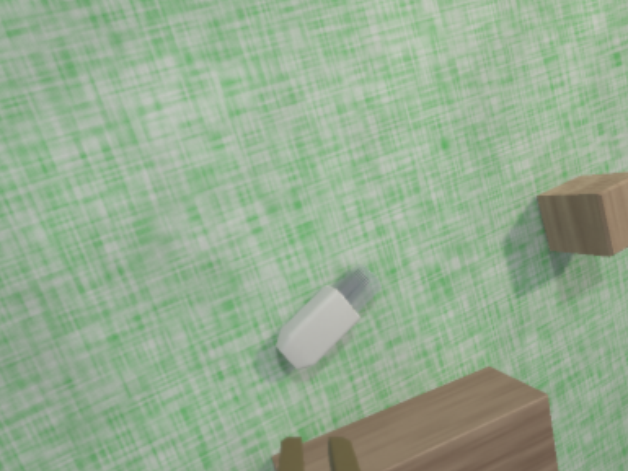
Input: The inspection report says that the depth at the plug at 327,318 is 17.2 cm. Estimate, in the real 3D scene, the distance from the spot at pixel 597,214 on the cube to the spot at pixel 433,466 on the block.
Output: 14.3 cm
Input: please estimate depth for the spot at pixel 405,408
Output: 20.1 cm
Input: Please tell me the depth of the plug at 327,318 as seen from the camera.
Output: 17.2 cm
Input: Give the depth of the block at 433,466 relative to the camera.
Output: 17.1 cm
